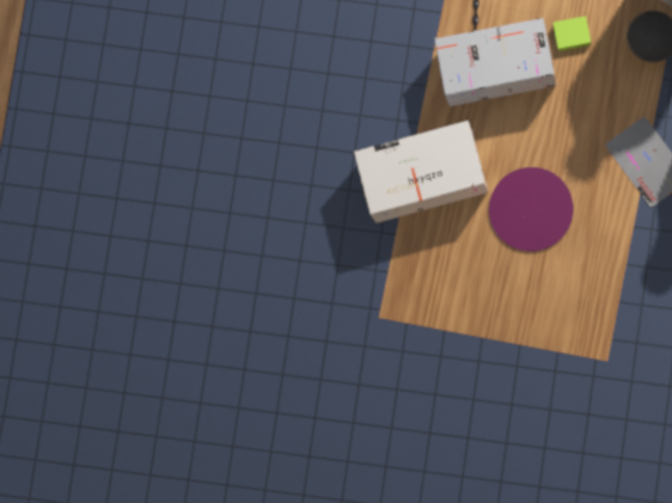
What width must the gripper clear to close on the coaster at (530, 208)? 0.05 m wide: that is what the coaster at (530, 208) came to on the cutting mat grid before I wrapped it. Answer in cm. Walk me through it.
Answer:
True span = 5.0 cm (from the question)
No estimate is needed, so the answer is 5.0 cm.
